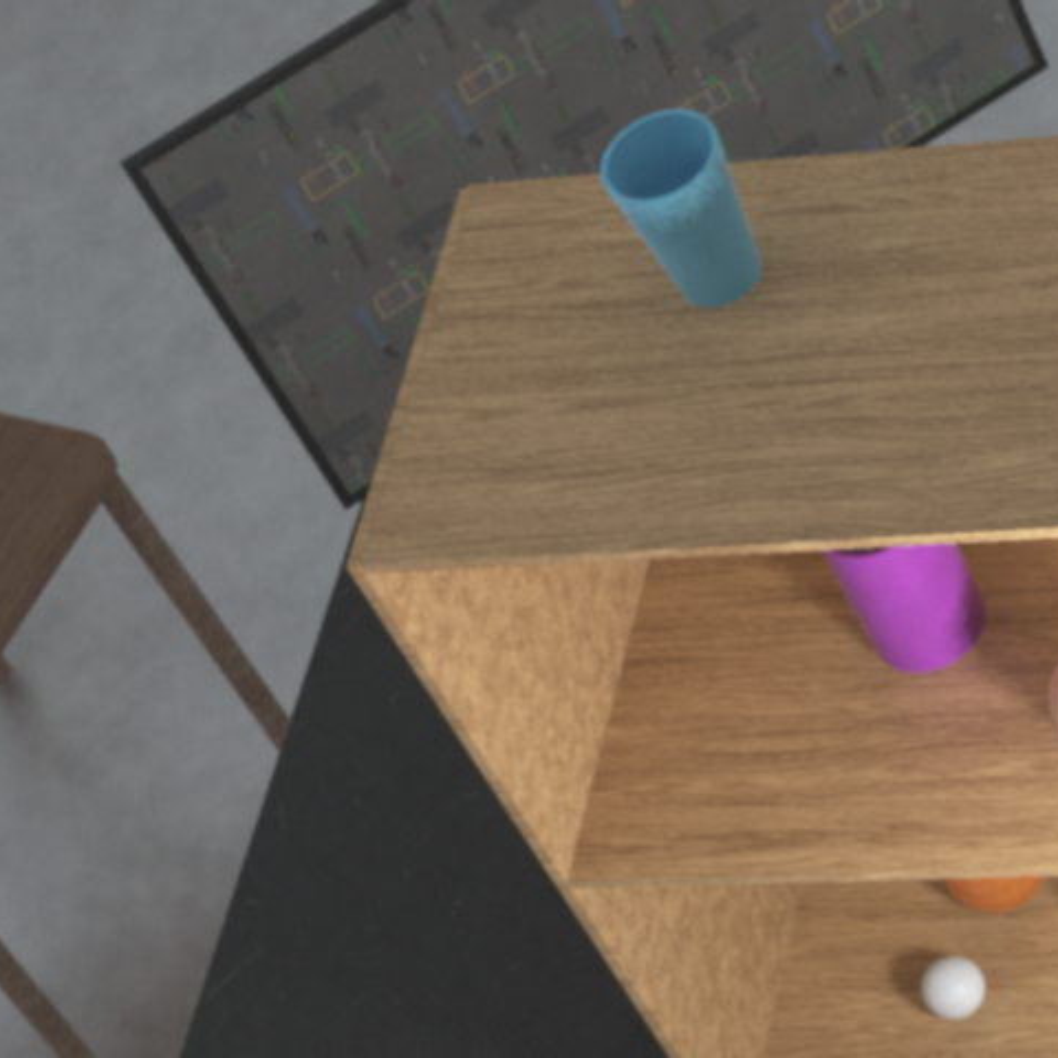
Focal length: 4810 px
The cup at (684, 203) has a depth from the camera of 2.54 m.
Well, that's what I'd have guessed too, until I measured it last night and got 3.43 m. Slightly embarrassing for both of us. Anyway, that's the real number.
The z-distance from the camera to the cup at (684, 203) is 3.43 m.
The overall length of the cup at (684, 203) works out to 0.15 m.
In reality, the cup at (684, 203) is 0.08 m wide.
